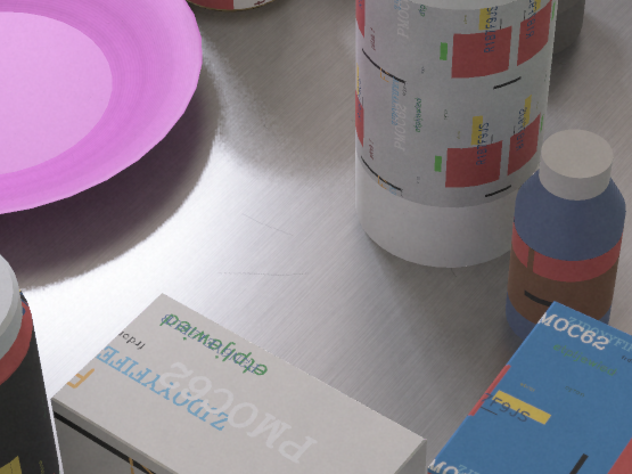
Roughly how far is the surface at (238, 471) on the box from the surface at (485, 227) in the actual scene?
roughly 220 mm
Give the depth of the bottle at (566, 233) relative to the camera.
roughly 790 mm
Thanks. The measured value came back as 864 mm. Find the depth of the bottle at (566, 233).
864 mm
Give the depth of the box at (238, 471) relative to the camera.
roughly 760 mm
